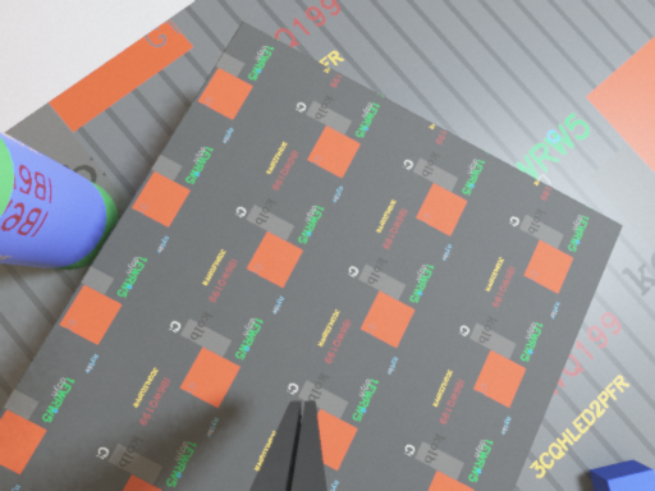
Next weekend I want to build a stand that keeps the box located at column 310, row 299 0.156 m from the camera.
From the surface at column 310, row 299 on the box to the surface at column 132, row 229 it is 0.076 m.
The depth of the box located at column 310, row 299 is 0.164 m.
